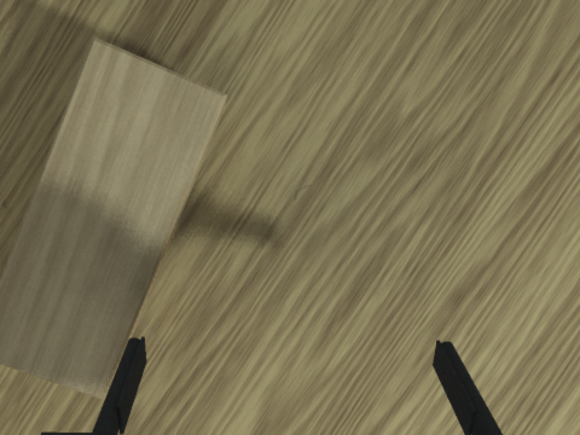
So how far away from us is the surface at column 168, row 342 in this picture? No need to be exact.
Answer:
23cm or so.
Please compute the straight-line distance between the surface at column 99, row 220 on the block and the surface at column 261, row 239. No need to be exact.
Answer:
Around 8cm, point to point.
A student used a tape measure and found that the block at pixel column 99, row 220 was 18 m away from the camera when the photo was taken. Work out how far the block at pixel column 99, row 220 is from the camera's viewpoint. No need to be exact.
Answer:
That 18 m doesn't fit this picture. I'd estimate 18cm.
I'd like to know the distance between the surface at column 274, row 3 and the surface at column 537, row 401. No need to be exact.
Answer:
My estimate is 23cm.
